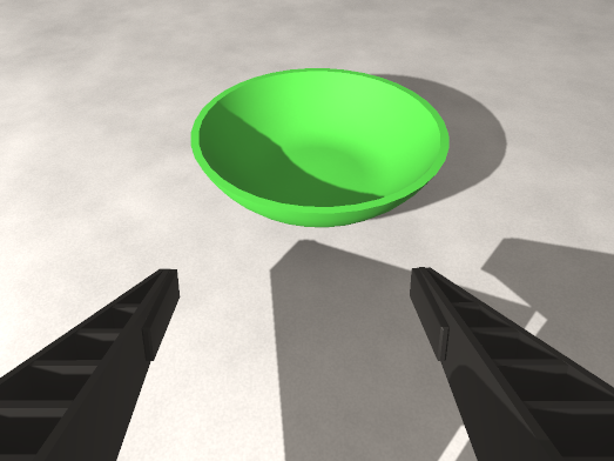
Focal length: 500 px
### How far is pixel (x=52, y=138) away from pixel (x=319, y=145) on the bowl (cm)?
I'd say 12.8 cm.

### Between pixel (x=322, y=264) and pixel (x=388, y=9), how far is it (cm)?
Close to 24 cm.

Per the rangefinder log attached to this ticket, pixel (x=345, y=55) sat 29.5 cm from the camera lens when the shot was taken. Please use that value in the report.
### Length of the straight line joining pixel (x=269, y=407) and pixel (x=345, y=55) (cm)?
I get 21.9 cm.

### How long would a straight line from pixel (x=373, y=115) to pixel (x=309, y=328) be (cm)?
I get 10.6 cm.

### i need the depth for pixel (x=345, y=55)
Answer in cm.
29.5 cm from the camera.

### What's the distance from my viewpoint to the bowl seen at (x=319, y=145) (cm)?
22.3 cm from the camera.

